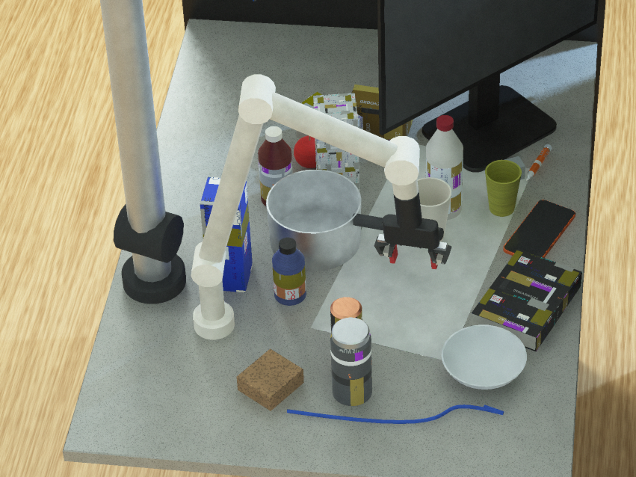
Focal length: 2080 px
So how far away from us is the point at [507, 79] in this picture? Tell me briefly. The depth is 4.1 metres.
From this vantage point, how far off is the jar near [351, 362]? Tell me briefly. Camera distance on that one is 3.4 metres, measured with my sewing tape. The depth is 3.4 metres.
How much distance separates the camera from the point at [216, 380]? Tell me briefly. The depth is 3.53 metres.
